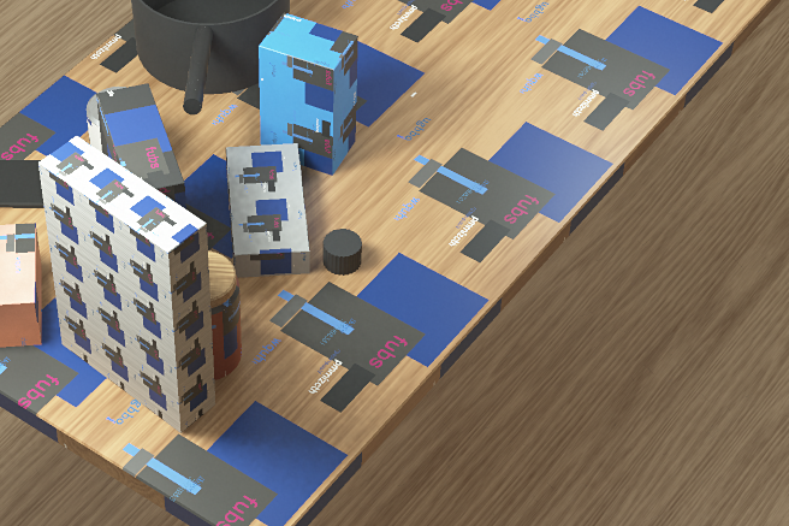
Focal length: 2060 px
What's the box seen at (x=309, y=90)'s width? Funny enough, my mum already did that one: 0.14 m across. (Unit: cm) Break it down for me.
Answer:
Physical size ~ 14.0 cm (from the question)
No estimate is needed, so the answer is 14.0 cm.
